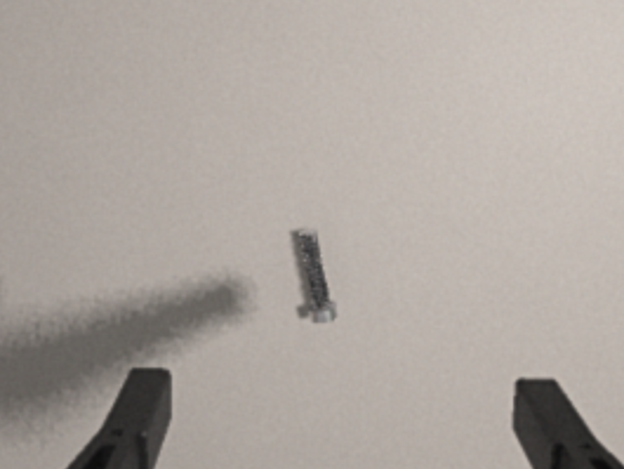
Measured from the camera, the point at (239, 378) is 0.305 m away.
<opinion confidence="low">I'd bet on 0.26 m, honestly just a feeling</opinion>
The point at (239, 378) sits 0.305 m from the camera.
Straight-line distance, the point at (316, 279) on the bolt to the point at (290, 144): 0.057 m.
